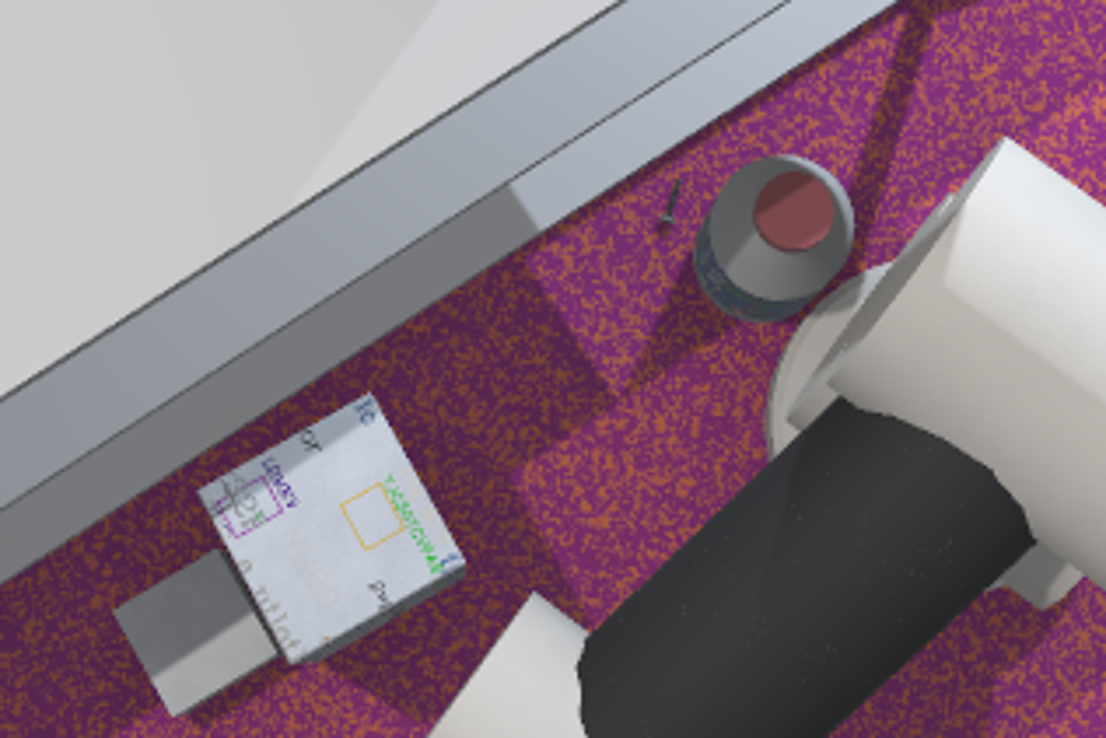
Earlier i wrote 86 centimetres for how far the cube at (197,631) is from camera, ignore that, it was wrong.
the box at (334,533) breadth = 7.1 centimetres.
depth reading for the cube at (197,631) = 120.2 centimetres.
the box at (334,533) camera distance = 105.8 centimetres.
